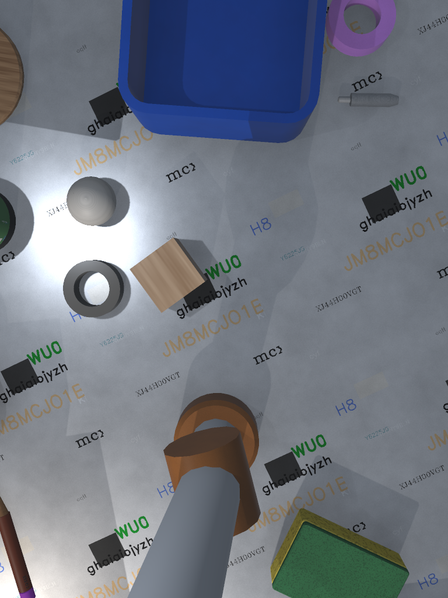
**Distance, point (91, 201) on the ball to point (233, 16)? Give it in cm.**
20.7 cm

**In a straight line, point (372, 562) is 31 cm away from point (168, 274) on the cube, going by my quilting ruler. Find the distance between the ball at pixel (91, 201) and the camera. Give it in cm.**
50.8 cm

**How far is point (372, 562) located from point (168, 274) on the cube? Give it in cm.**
31 cm

